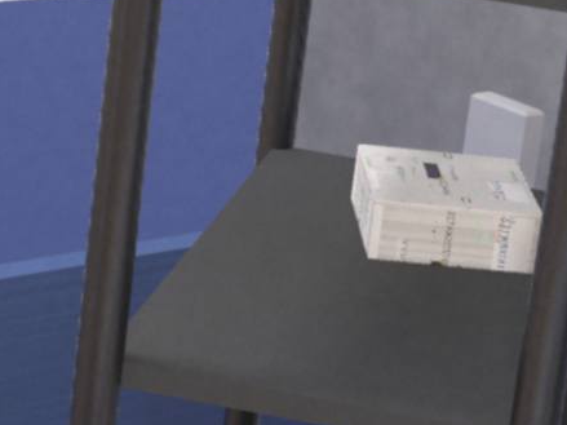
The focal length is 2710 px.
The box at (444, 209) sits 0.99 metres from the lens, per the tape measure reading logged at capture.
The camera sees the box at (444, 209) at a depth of 0.99 metres.
